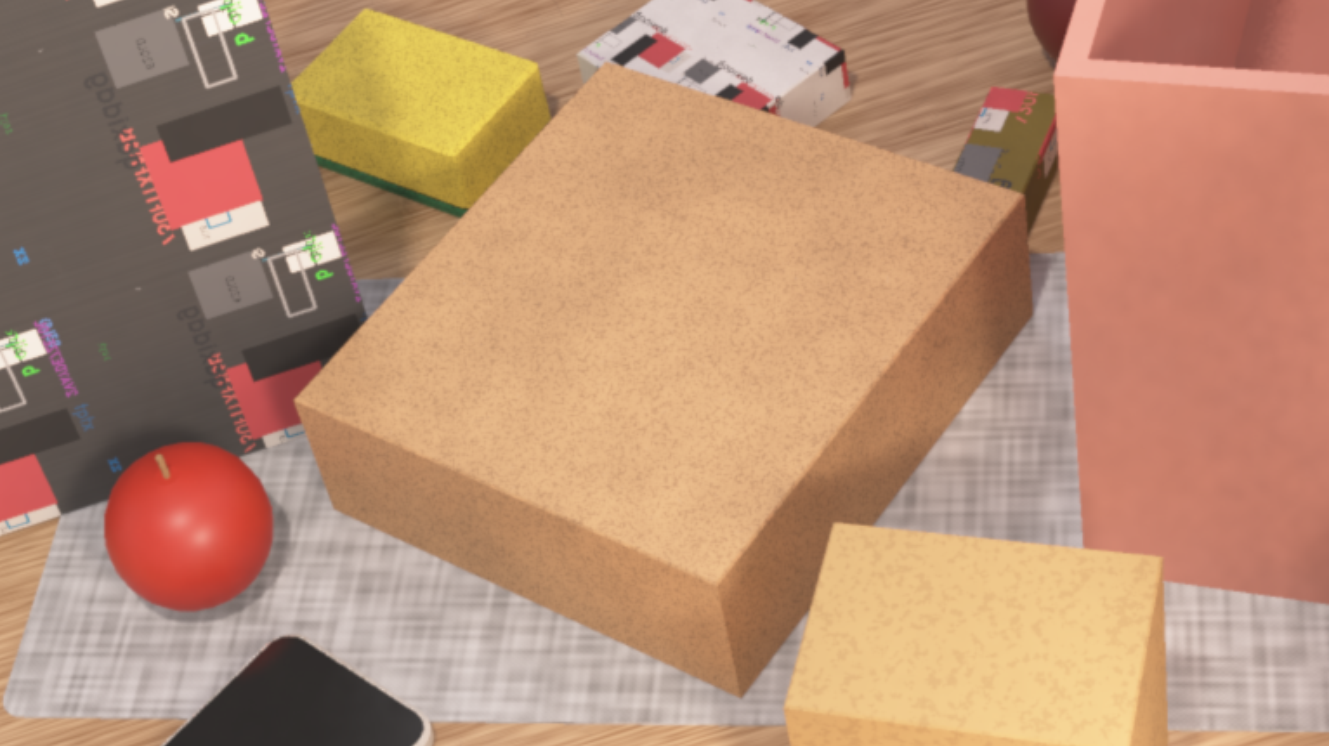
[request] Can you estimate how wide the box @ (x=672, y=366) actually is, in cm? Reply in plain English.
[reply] Just about 18.9 centimeters.
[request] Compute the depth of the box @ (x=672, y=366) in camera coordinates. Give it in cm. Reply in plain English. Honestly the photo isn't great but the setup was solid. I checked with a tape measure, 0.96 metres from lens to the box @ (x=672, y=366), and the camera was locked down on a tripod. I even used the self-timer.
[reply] 96 centimeters from the camera.
